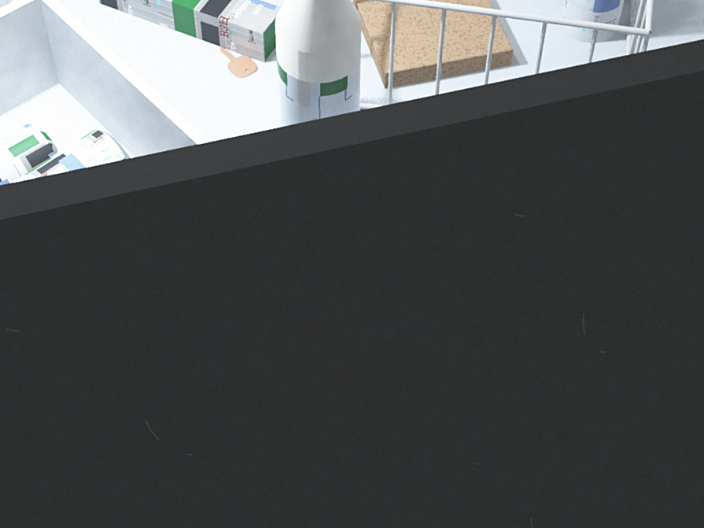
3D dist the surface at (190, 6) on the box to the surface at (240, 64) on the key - 8 centimetres
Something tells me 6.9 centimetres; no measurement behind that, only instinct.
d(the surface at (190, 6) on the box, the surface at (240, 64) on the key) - 8 centimetres
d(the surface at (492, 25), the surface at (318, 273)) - 63.3 centimetres
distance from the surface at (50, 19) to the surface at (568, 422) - 69.1 centimetres
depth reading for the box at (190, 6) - 141.2 centimetres
